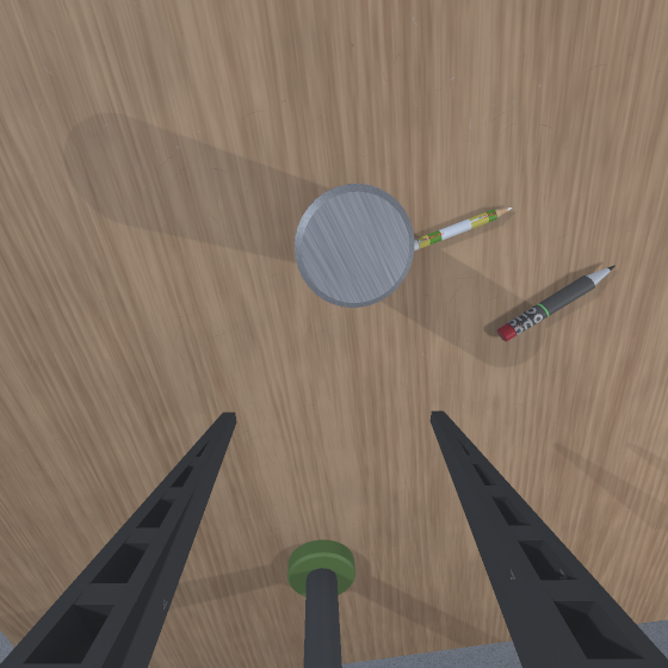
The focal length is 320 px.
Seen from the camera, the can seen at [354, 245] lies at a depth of 6.7 in.
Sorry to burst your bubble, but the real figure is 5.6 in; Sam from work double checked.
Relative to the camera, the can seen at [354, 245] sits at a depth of 5.6 in.
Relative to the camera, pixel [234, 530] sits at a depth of 13.4 in.
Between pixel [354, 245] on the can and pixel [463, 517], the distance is 13.5 in.
